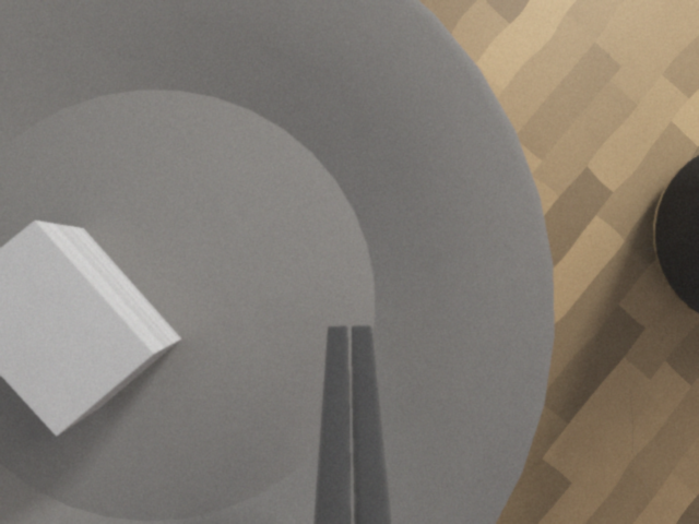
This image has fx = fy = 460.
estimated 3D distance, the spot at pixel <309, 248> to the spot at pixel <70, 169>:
7 cm
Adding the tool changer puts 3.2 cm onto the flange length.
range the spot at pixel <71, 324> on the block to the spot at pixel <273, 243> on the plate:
5 cm
